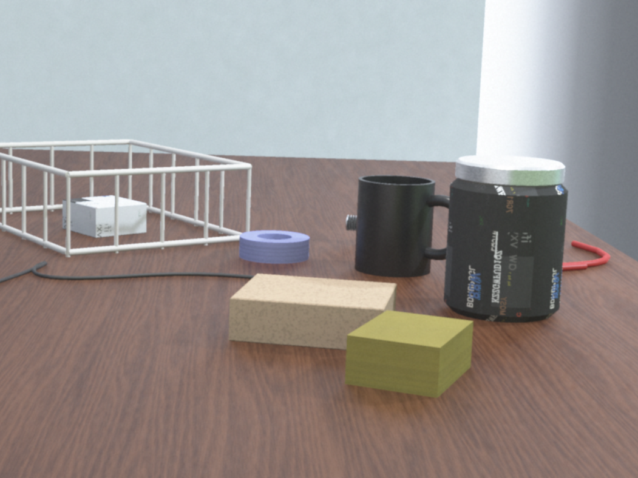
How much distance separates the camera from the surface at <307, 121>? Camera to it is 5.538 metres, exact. 5.538 metres
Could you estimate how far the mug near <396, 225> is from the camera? Approx. 1.047 metres
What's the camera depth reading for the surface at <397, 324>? Approx. 0.763 metres
